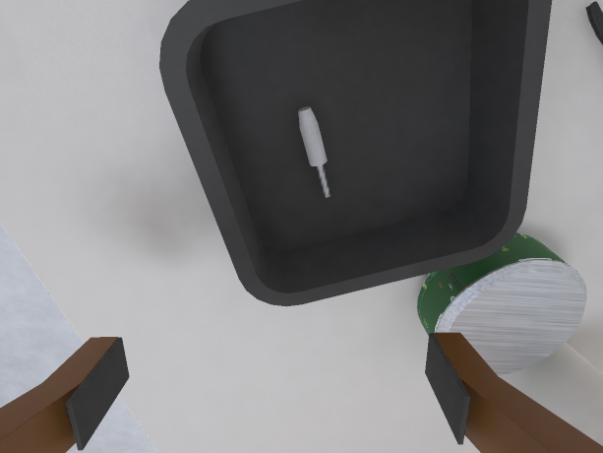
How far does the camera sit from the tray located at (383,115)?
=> 0.162 metres
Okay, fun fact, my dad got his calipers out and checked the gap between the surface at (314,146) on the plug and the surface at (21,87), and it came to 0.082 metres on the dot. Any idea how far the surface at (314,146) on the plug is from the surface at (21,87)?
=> 0.082 metres
